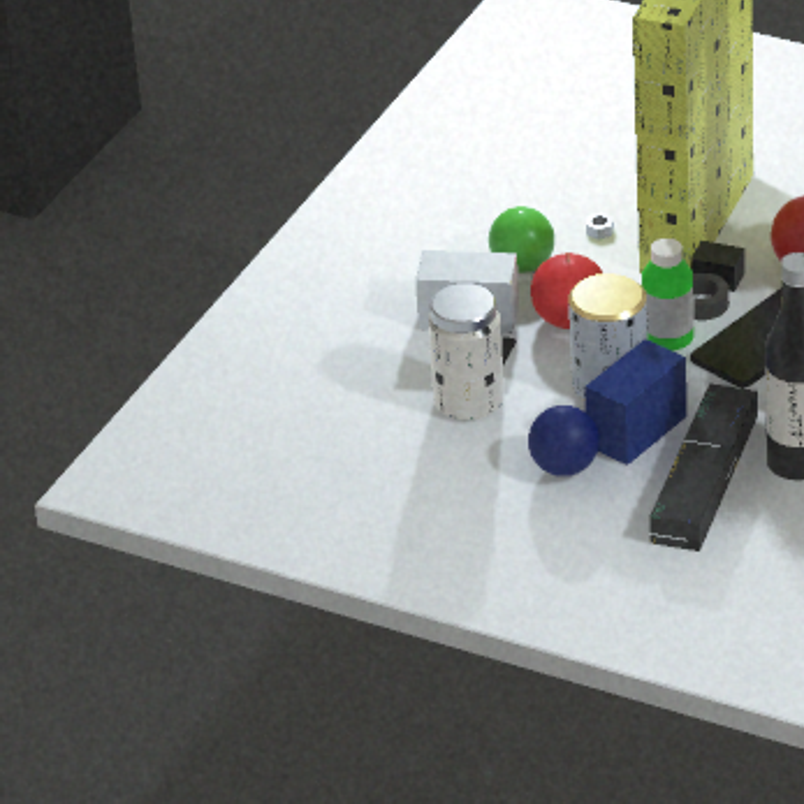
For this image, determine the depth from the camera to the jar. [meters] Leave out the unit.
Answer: 3.9
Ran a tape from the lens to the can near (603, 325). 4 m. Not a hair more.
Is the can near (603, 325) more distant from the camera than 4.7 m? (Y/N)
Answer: N
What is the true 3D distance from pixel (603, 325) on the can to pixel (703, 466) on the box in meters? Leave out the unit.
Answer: 0.2
